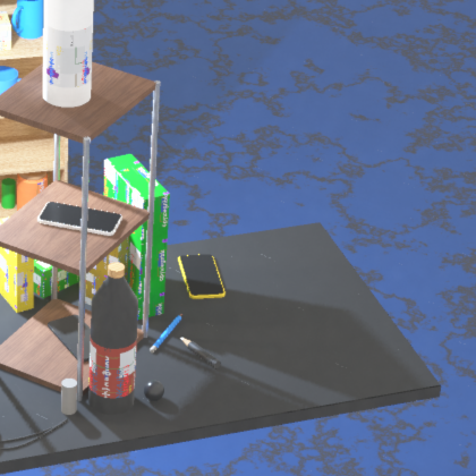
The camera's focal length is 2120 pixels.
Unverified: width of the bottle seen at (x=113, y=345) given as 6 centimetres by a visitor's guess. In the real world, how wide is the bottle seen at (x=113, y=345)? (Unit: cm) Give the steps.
Distance from the camera ≈ 397.1 cm
Edge pixels: (91, 337), (136, 339)
Size in the image = √((136 − 91)² + (339 − 337)²) = 45 px
Actual size = distance from the camera × size in the image / focal length = 397.1 × 45 / 2120 = 8.4 cm
